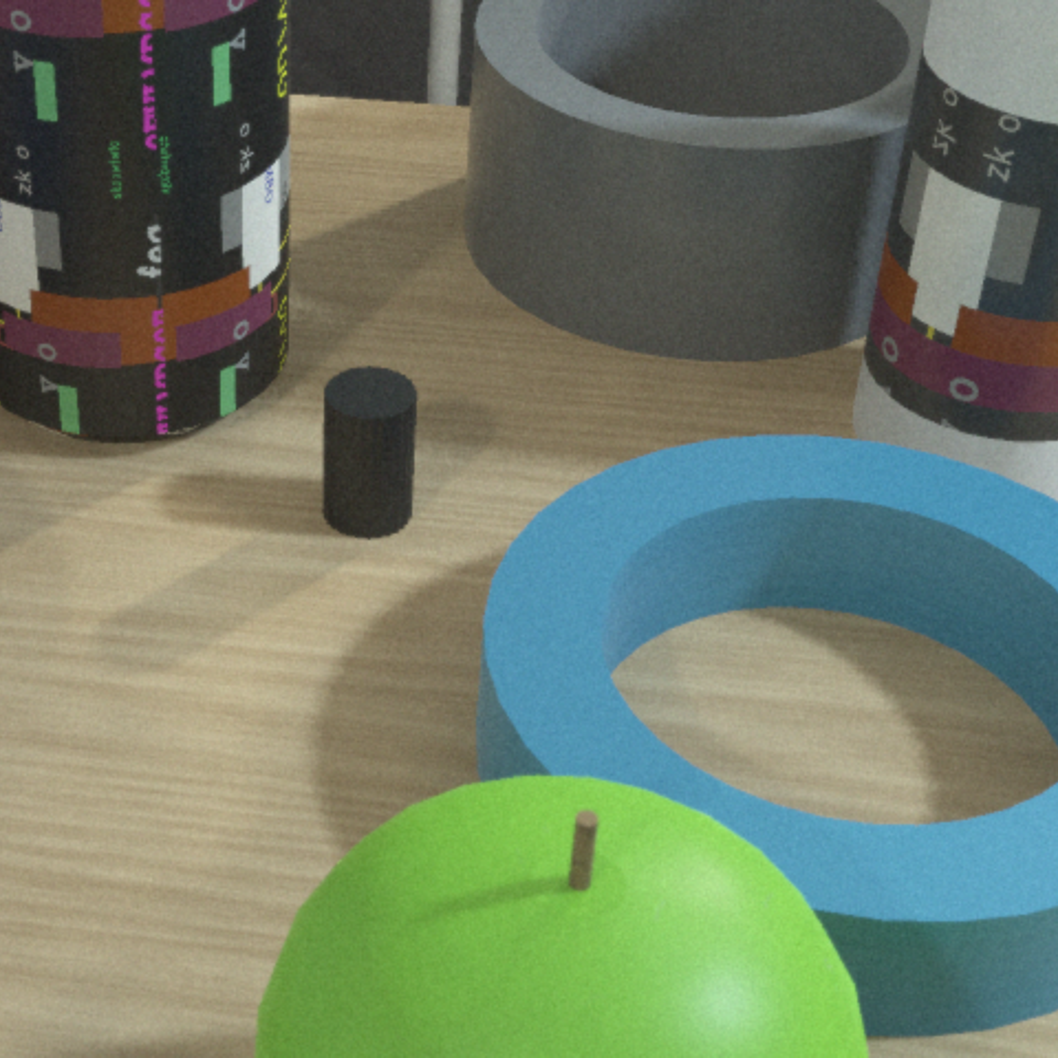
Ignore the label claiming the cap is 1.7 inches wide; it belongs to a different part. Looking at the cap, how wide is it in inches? roughly 0.6 inches
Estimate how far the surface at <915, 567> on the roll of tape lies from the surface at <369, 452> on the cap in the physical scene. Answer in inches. roughly 3.7 inches
